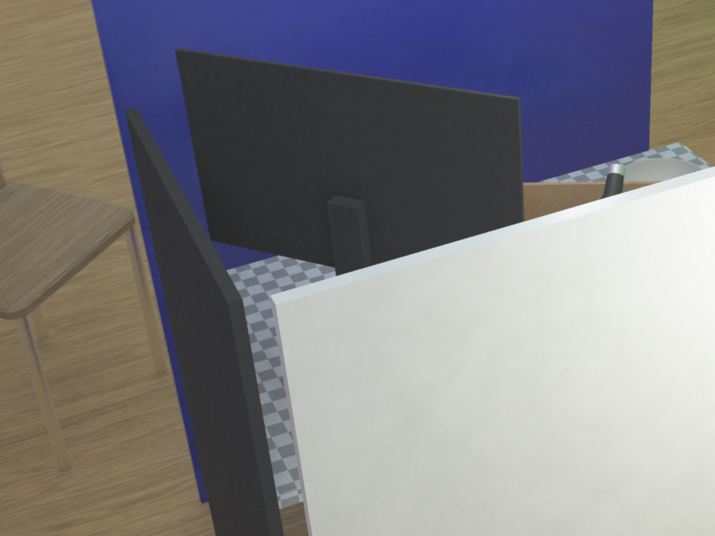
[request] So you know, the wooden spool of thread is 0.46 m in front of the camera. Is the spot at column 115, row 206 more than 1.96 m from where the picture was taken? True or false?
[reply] true
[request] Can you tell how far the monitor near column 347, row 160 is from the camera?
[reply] 2.08 m
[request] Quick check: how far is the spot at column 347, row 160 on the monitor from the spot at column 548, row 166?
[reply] 0.84 m
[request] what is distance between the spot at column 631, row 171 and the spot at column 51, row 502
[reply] 1.45 m
